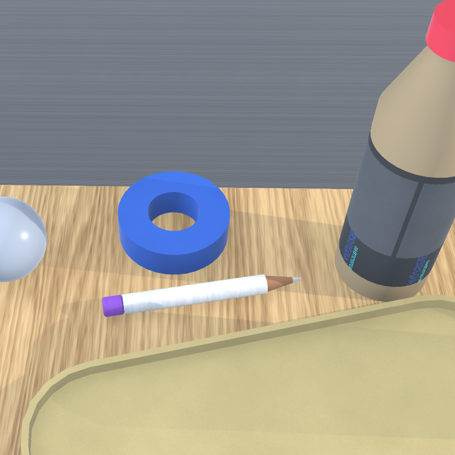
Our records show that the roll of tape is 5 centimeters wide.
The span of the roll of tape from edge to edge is 5 centimeters.
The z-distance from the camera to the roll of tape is 32 centimeters.
